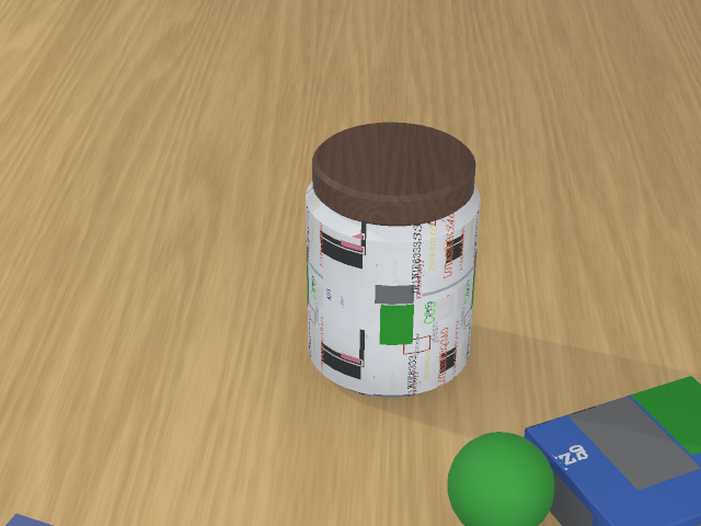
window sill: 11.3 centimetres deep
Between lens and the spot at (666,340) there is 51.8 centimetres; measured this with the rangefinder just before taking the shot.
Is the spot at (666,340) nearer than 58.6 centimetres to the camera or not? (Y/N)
Y

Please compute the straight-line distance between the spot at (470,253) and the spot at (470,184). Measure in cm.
2.8 centimetres

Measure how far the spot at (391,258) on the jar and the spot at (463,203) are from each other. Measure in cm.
3.3 centimetres

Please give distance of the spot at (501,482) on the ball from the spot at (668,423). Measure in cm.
7.4 centimetres

